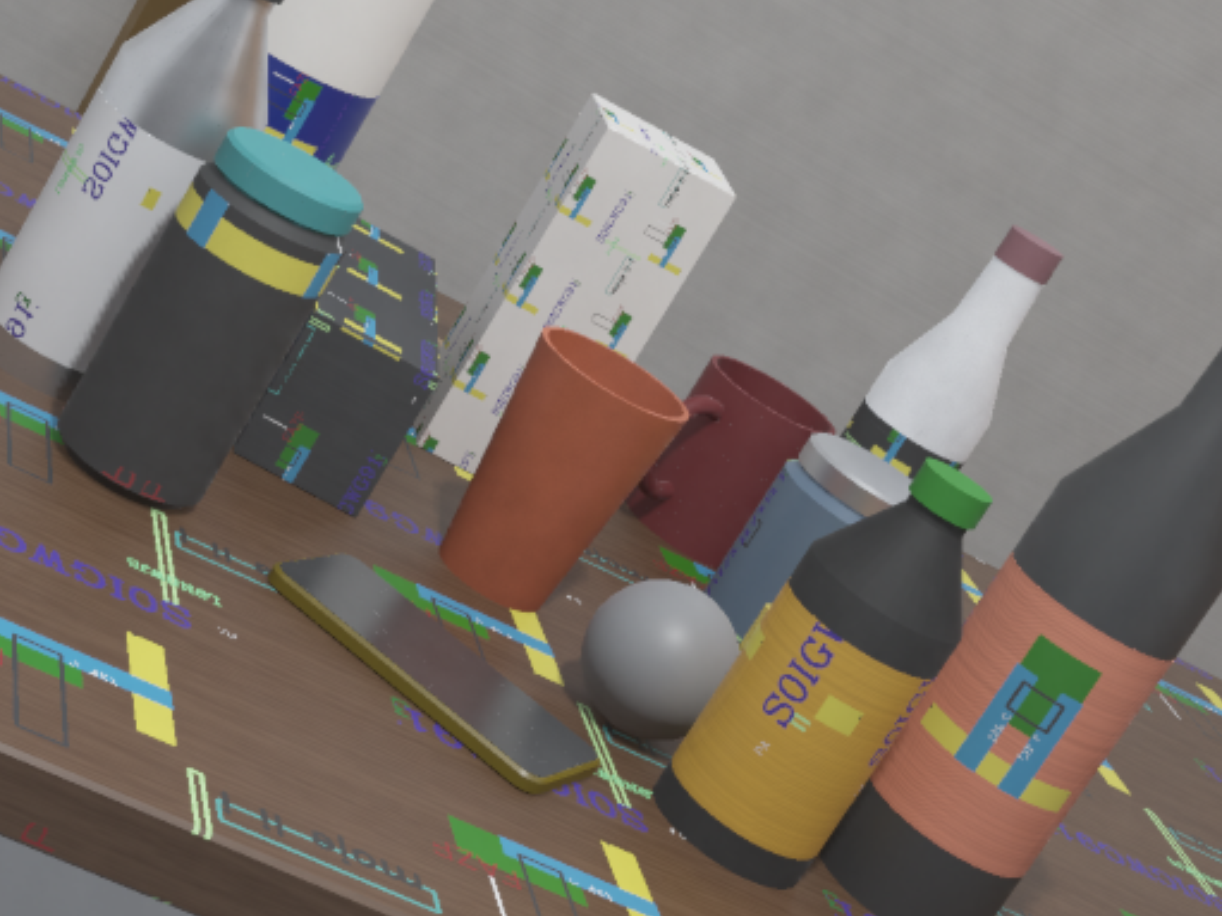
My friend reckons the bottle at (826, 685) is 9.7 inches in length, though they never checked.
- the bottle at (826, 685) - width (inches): 2.7
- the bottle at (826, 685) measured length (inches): 7.1
